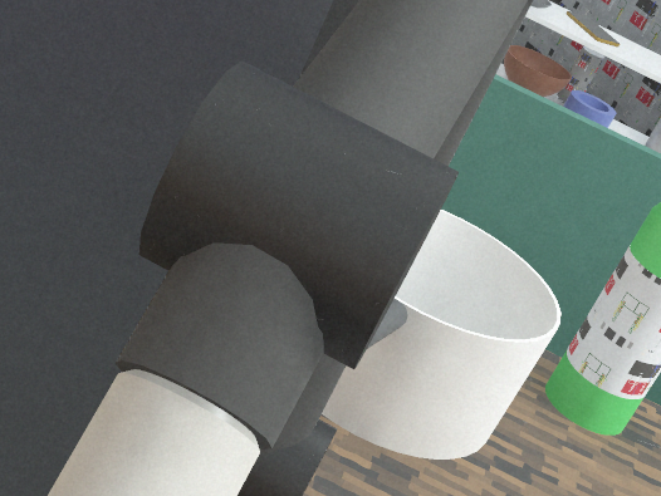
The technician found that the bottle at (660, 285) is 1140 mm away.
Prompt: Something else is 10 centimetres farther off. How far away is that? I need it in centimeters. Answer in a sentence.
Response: Going by the figure you gave, it's 124 centimetres.

